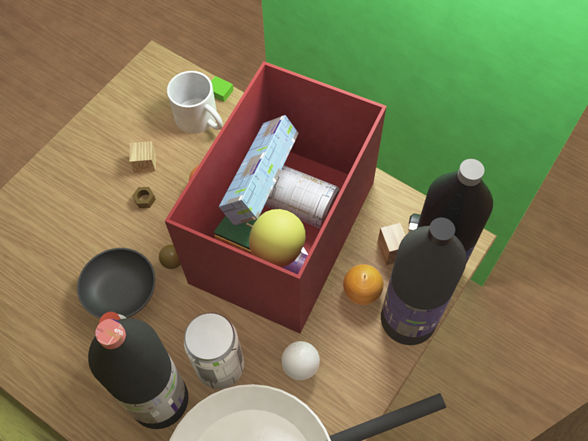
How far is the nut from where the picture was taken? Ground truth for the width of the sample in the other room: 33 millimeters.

1229 millimeters

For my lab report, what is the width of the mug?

74 millimeters

